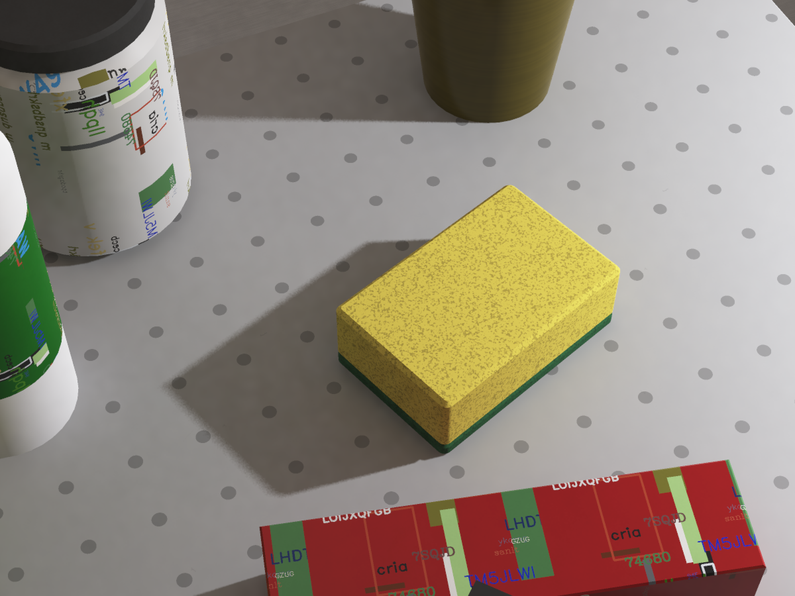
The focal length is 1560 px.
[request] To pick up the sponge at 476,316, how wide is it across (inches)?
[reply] 2.9 in
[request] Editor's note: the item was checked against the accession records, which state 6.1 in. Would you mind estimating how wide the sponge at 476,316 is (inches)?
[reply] 6.1 in
